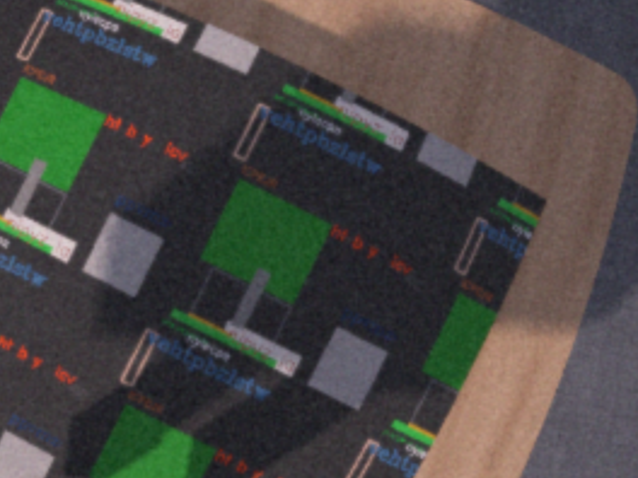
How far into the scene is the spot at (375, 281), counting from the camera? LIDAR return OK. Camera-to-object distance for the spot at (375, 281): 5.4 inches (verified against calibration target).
5.4 inches

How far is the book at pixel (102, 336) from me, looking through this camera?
5.1 inches

